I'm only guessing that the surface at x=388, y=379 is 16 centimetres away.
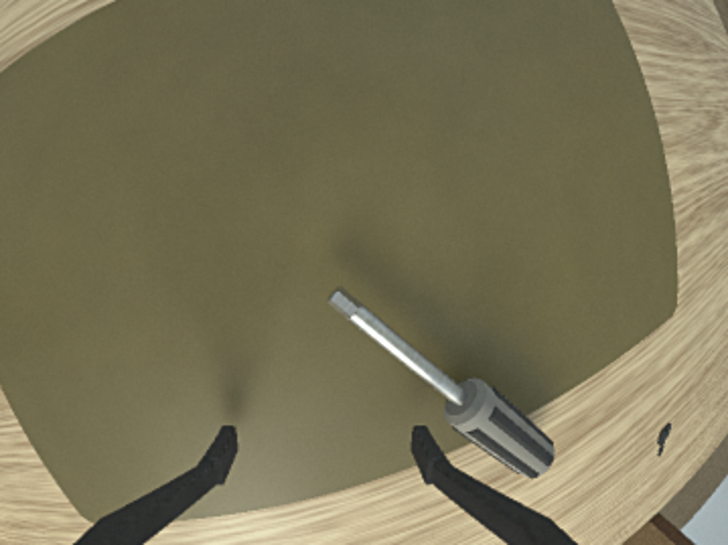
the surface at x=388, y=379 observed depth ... 15 centimetres
